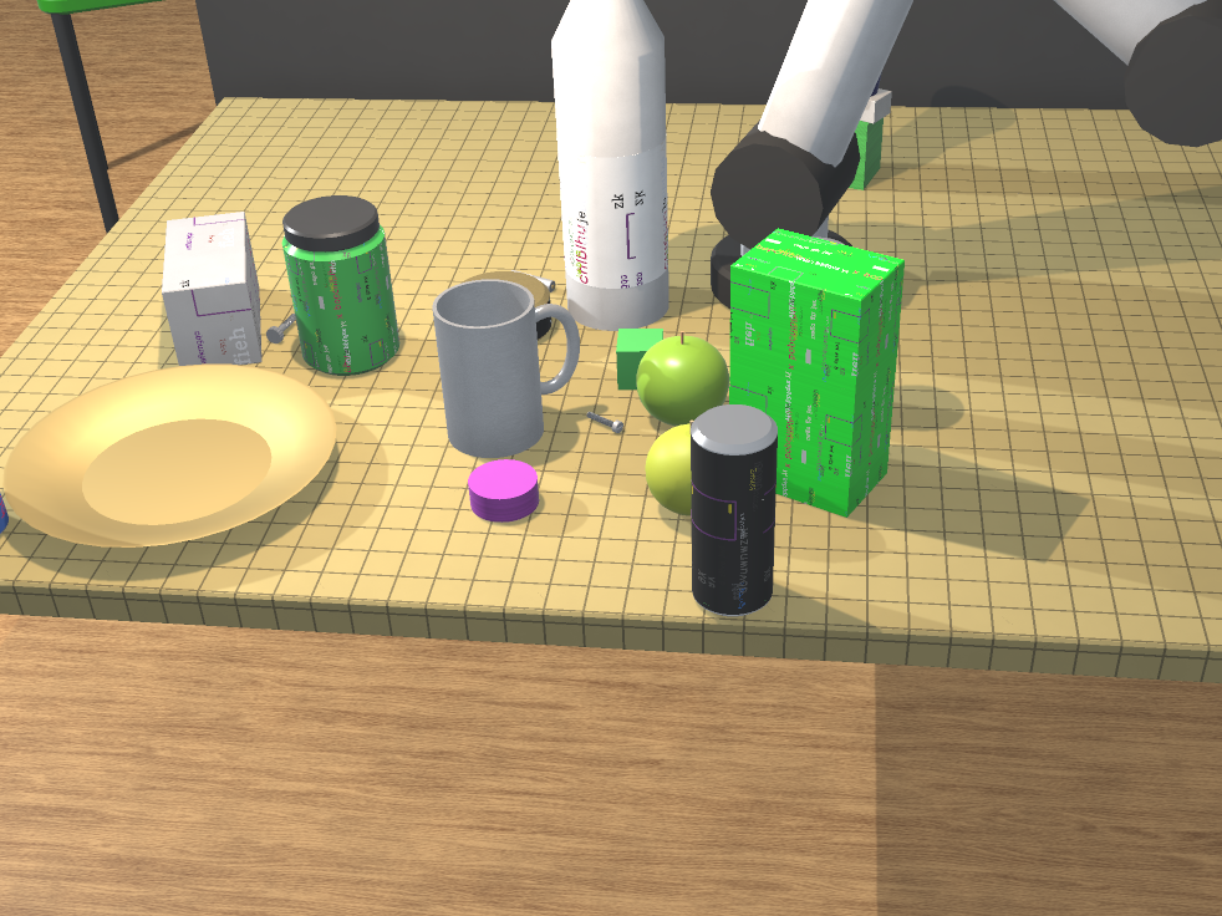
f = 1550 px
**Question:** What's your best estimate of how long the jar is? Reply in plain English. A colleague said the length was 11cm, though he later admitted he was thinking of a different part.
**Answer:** around 14.1cm

